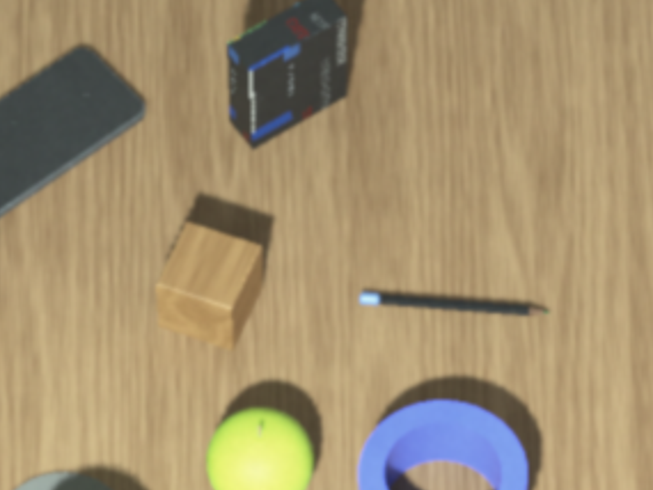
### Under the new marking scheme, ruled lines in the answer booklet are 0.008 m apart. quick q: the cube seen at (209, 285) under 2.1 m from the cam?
Nope

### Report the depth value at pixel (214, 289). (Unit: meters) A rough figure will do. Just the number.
3.2

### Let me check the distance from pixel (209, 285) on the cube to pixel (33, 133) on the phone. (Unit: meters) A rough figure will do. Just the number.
0.2

